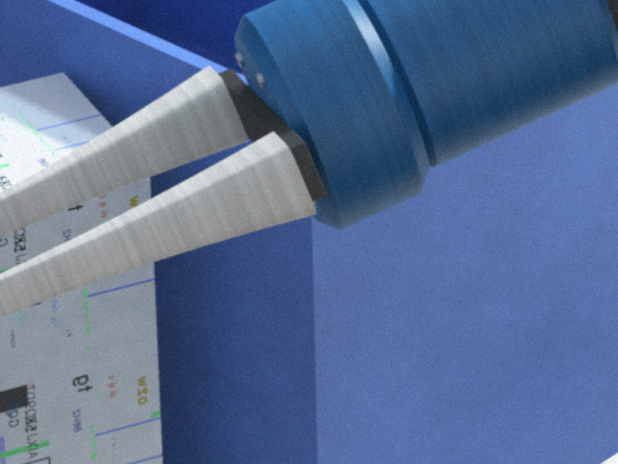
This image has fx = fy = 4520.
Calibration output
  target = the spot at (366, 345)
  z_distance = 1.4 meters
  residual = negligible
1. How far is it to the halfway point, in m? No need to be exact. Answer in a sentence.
Going by the figure you gave, it's 0.7 meters.
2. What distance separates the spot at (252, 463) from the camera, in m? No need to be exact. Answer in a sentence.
That's 1.4 meters.
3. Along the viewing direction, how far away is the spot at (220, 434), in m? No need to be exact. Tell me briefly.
1.4 meters from the camera.
